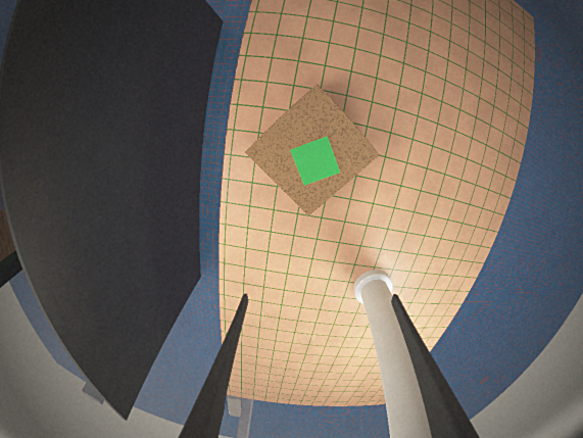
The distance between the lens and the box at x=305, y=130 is 34 centimetres.
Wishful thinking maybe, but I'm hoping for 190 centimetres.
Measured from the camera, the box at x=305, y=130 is 34 centimetres away.
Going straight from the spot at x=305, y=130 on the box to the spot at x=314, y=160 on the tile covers 5 centimetres.
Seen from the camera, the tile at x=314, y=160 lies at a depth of 36 centimetres.
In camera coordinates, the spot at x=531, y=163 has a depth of 104 centimetres.
